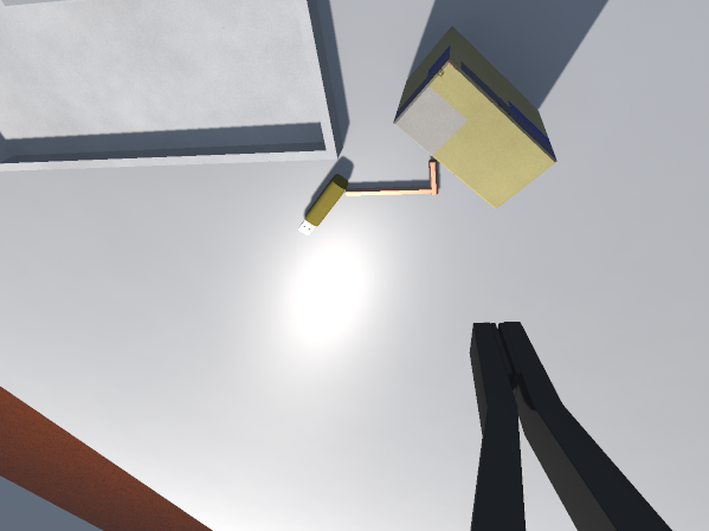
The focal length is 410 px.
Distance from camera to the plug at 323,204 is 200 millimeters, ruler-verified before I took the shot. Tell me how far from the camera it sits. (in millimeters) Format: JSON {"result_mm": 200}
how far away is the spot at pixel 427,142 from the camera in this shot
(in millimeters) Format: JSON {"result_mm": 132}
